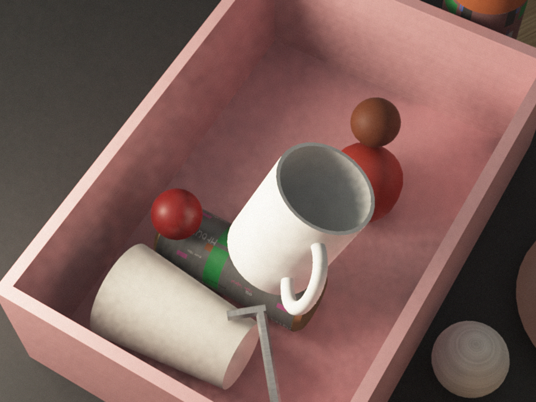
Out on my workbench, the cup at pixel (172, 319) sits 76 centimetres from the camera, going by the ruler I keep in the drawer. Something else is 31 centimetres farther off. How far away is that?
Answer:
It works out to 107 centimetres.
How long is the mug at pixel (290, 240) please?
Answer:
11.7 centimetres.
